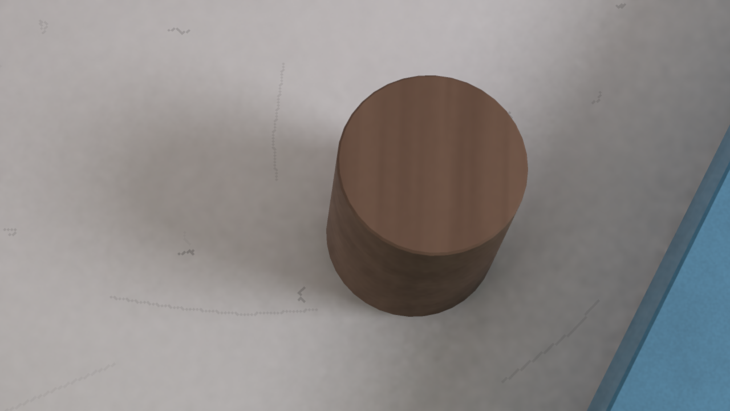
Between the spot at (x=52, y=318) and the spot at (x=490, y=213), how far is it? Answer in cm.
11.3
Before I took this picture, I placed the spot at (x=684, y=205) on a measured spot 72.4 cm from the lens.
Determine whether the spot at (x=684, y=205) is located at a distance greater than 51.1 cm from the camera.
yep
